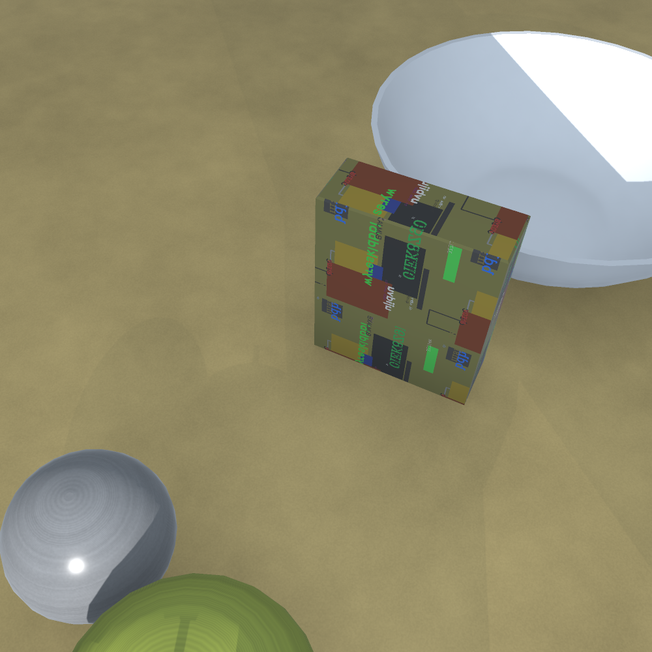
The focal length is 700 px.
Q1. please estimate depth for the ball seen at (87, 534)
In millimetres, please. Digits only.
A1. 210

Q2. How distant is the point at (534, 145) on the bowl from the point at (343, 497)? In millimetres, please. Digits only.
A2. 250

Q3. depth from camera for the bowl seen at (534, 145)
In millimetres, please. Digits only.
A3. 412

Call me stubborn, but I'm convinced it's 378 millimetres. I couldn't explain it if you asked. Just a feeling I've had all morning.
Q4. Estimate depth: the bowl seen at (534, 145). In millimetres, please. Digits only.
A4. 412

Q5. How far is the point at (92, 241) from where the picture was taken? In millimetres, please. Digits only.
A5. 366

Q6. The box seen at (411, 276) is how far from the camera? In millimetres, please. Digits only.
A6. 262

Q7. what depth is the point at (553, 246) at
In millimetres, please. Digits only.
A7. 365

